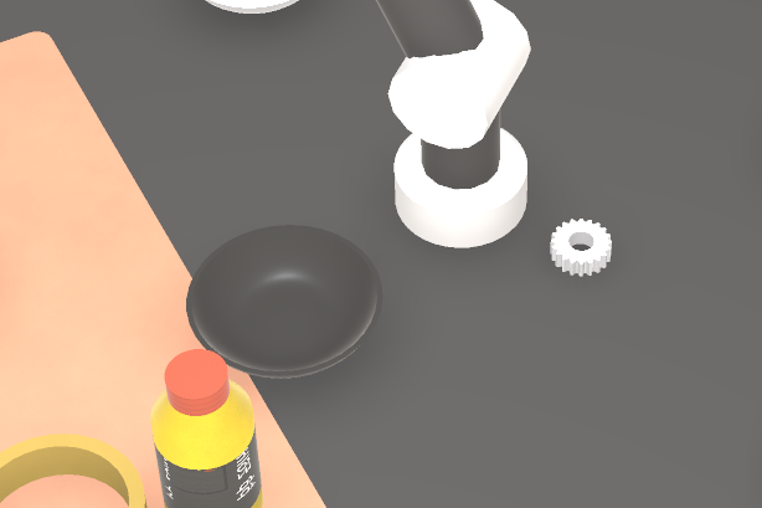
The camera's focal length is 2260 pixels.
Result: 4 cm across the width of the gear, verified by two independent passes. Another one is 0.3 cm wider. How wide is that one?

4.3 cm

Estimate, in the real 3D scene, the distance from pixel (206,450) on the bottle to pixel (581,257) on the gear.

About 31.6 cm

